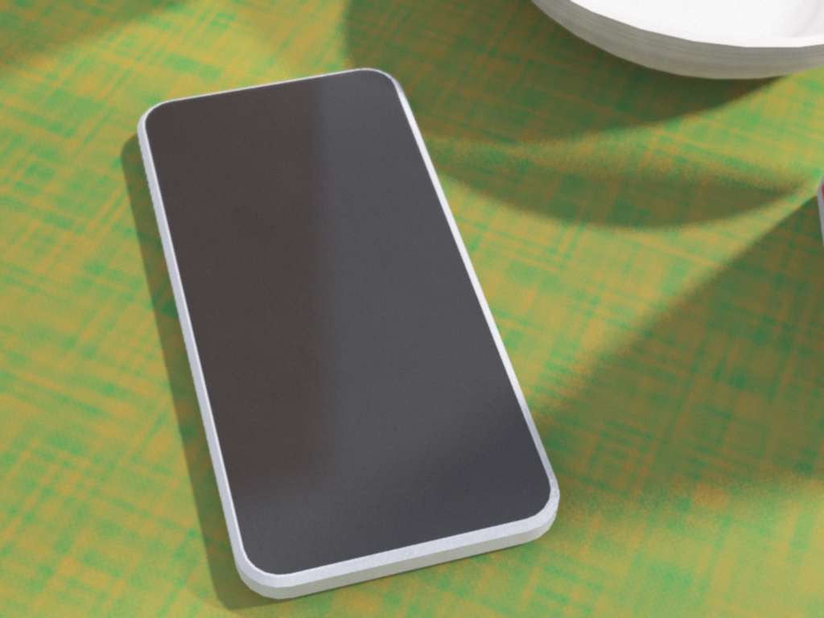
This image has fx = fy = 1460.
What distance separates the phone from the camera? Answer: 33.4 cm
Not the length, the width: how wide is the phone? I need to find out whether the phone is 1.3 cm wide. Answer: 7 cm
